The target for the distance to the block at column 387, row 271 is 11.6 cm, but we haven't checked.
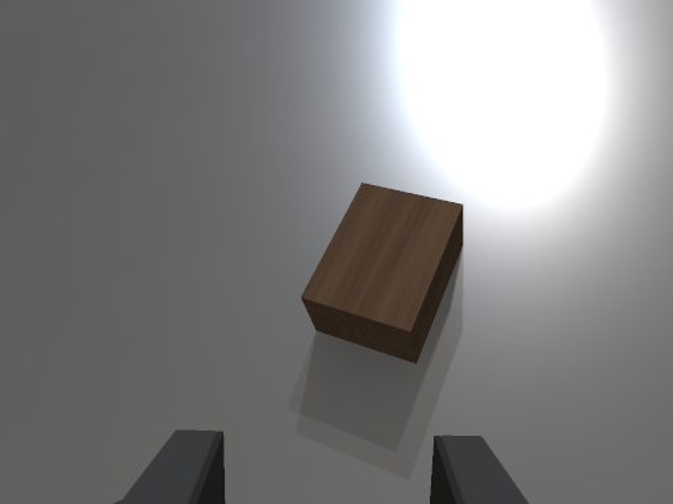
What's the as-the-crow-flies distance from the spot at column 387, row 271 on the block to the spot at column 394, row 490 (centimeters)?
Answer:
5.5 cm
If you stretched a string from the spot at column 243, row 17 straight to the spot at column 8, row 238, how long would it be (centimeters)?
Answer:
14.6 cm
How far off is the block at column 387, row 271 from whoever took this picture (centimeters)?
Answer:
15.3 cm
